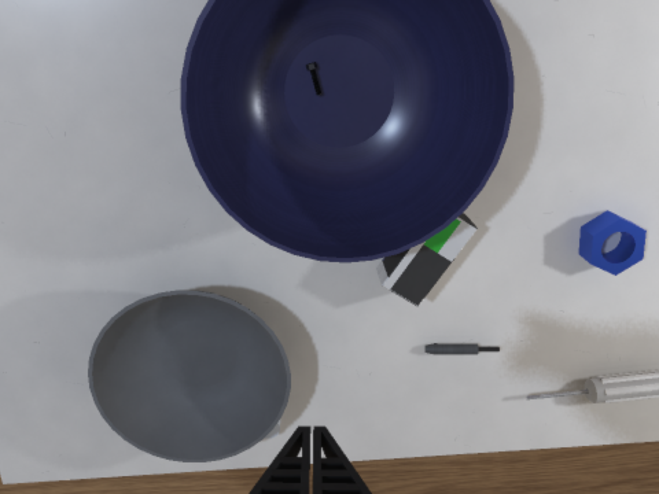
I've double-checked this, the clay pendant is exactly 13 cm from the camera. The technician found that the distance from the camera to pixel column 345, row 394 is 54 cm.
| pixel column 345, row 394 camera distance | 54 cm. |
